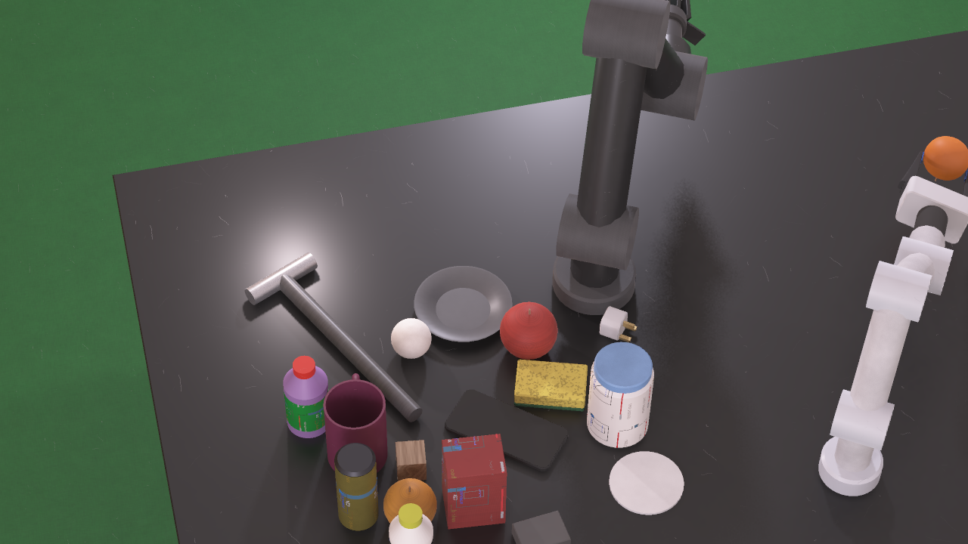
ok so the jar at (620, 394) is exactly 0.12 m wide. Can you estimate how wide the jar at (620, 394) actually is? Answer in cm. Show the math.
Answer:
True size ≈ 12.0 cm (from the question)
So the width is 12.0 cm.
